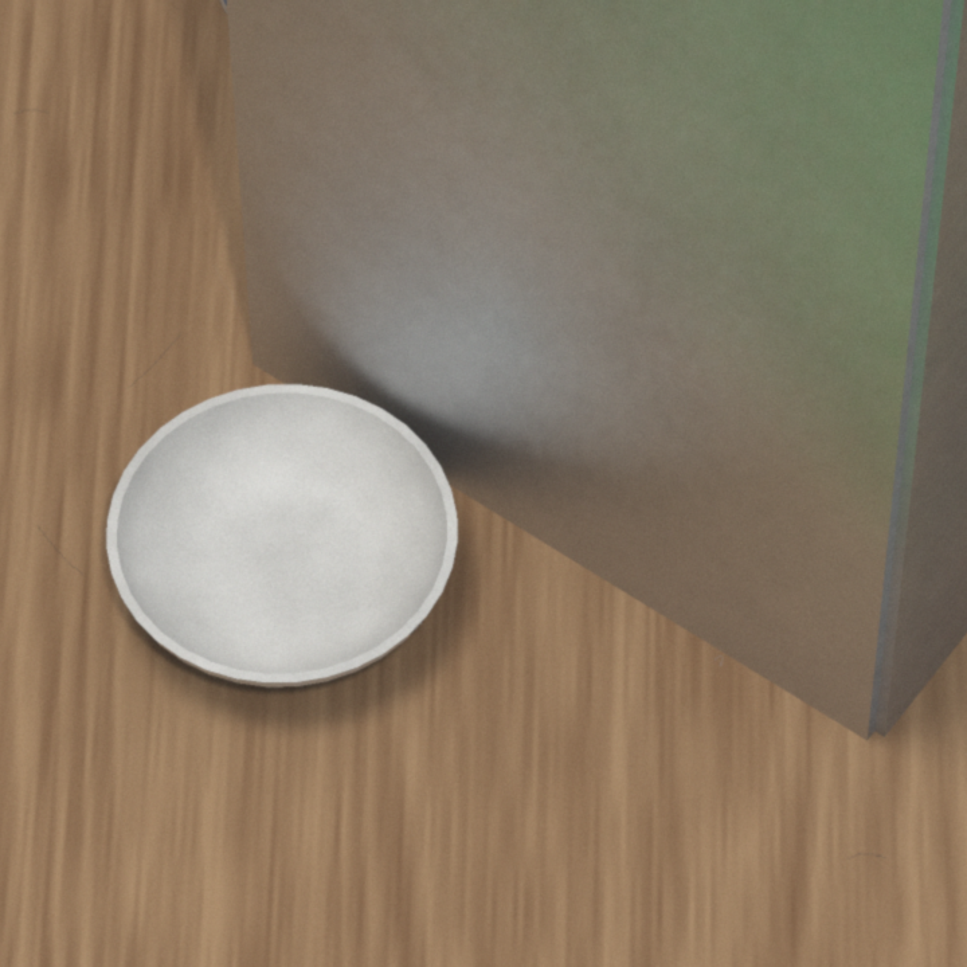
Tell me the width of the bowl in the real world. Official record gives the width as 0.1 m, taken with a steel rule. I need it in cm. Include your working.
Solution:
Actual size = 10.0 cm, as given
No estimate is needed, so the answer is 10.0 cm.
